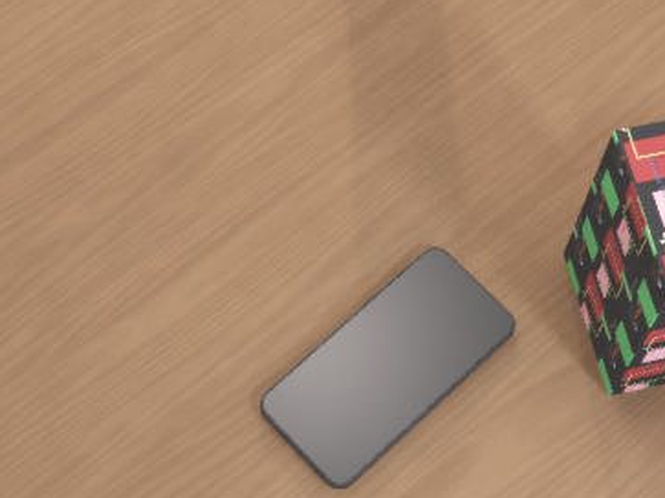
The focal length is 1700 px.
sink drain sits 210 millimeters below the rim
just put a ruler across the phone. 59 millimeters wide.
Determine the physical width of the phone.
59 millimeters
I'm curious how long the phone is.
about 124 millimeters
